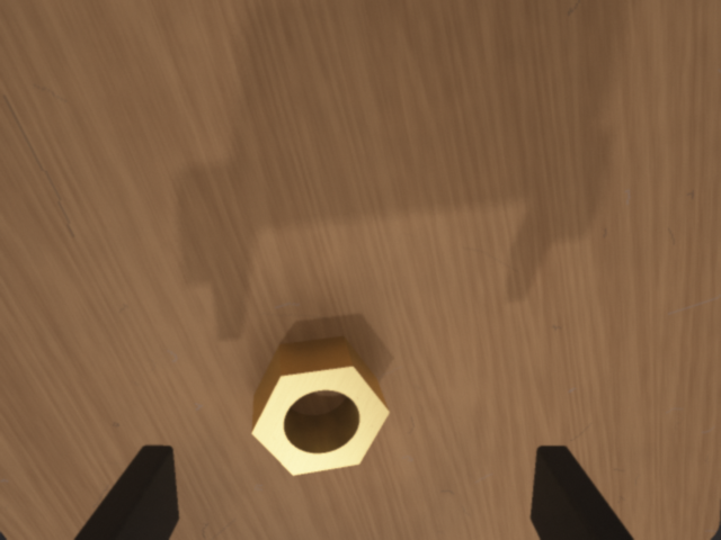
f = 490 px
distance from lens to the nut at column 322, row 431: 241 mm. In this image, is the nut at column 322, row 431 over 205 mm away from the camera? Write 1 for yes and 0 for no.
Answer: 1
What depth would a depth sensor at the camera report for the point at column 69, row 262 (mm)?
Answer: 205 mm.
